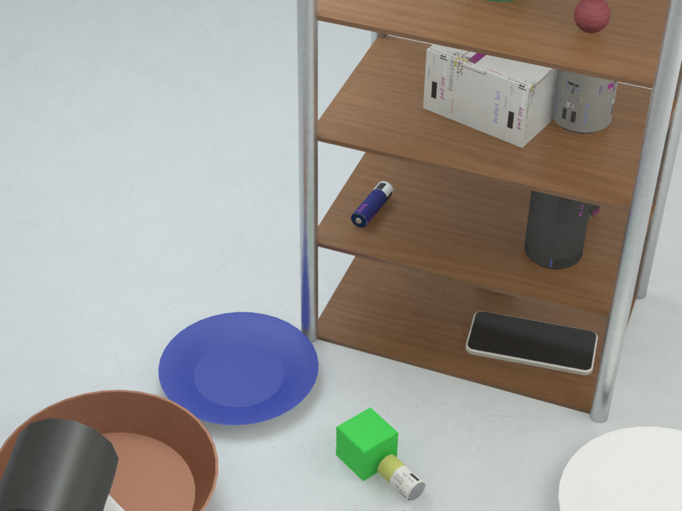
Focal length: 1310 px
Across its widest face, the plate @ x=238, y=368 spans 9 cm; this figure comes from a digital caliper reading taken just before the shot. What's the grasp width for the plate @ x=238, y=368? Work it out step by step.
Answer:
Real size = 9.0 cm (as stated)
There's nothing to calculate: the width is 9.0 cm.
